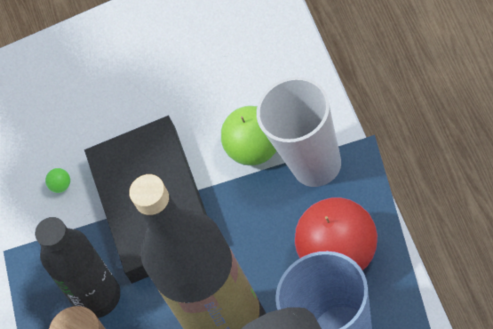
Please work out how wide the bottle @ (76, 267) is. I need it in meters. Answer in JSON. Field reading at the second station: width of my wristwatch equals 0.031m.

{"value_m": 0.05}

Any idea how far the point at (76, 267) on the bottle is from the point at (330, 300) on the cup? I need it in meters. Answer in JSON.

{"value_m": 0.25}

